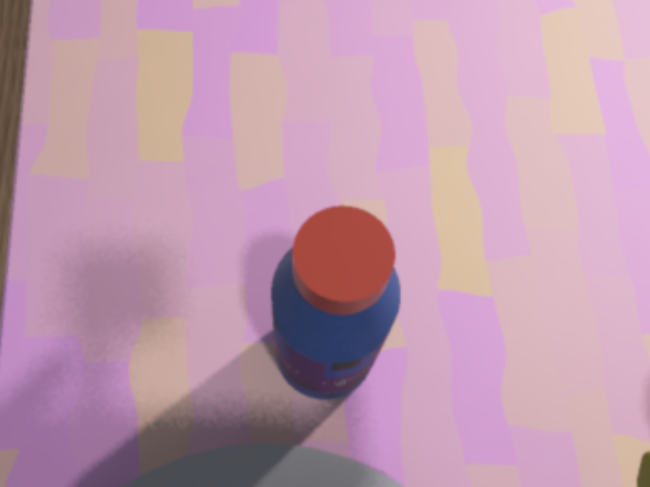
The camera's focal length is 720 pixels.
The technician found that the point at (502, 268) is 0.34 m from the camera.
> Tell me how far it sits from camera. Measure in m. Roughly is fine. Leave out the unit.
0.34
